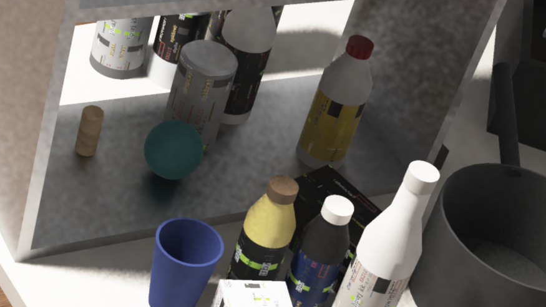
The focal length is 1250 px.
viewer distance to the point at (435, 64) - 1.47 m
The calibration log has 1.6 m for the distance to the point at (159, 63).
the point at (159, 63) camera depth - 1.6 m
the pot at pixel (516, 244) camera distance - 1.54 m
